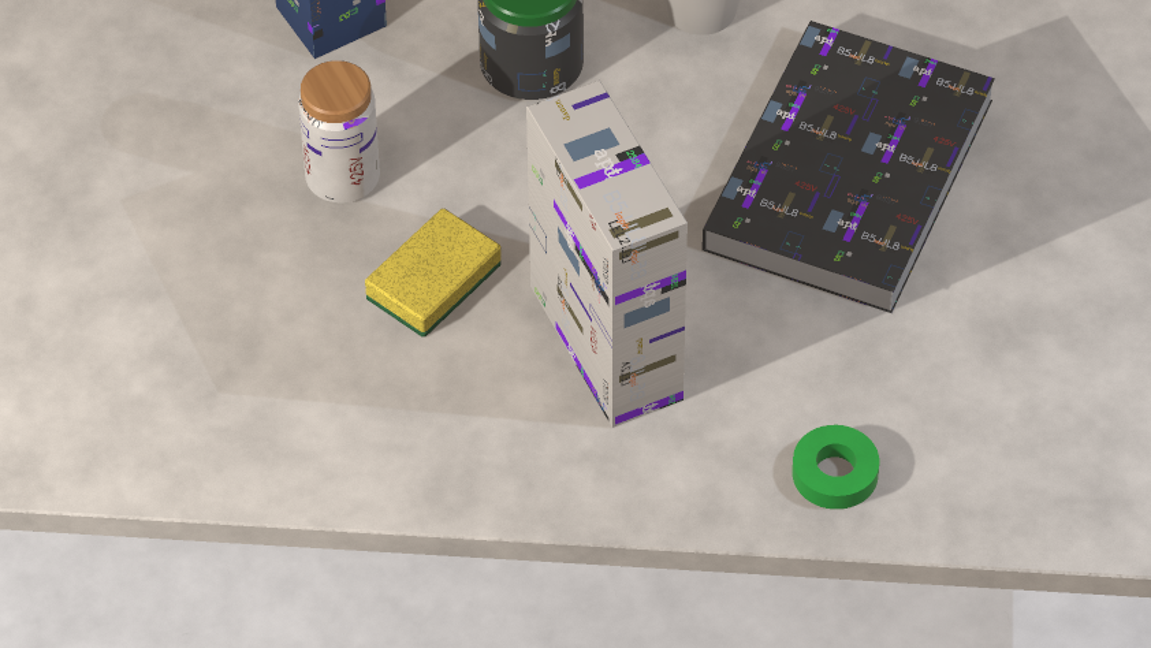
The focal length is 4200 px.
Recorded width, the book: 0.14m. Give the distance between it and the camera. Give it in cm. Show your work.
Actual span: about 14.0 cm (your figure)
Edge pixels: (758, 121), (941, 208)
Span in the image = sqrt((941 - 758)^2 + (208 - 121)^2) = 203 px
Depth = focal length * actual span / span in the image = 4200 * 14.0 / 203 = 289.7 cm
